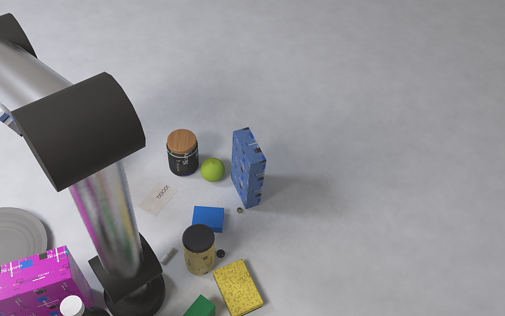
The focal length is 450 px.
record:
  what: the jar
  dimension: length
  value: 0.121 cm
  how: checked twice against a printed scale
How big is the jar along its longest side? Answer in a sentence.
That 0.121 cm doesn't fit this picture. I'd estimate 0.121 m.
